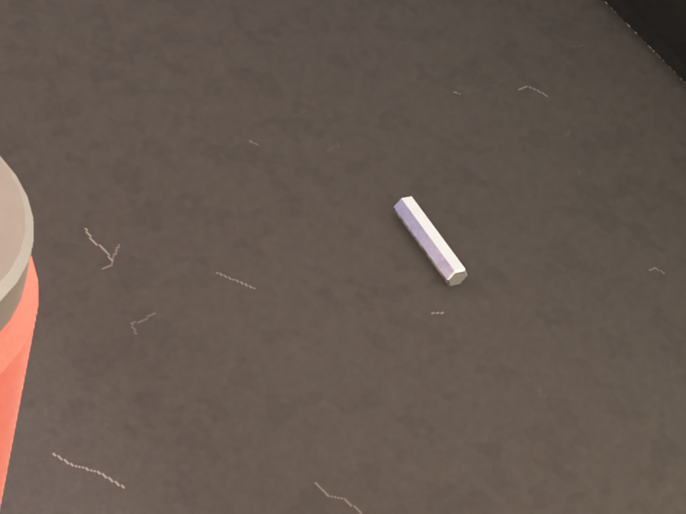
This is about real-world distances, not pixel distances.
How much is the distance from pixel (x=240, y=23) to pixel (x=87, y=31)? 5.1 centimetres.
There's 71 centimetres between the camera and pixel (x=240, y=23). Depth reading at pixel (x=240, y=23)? 71 centimetres.
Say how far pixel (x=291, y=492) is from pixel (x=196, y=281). 7.7 centimetres.
